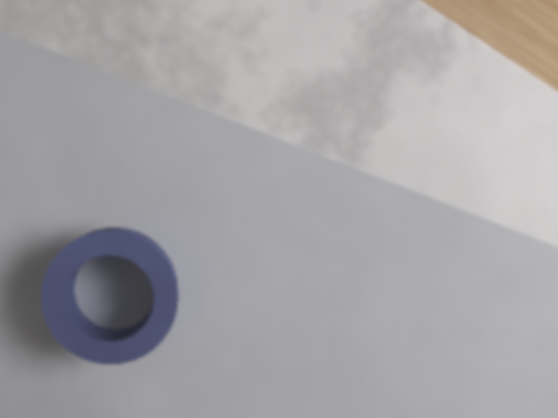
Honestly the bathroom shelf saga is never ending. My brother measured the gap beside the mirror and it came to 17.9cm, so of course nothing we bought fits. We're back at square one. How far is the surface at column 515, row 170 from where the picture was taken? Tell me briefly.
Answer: About 25.2cm from the camera.
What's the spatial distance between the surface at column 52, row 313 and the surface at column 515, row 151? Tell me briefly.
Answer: roughly 18.9cm
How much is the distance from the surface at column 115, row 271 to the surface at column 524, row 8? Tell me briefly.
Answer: Close to 86.9cm.
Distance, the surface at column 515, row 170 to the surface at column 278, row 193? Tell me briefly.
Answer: Somewhere around 9.5cm.
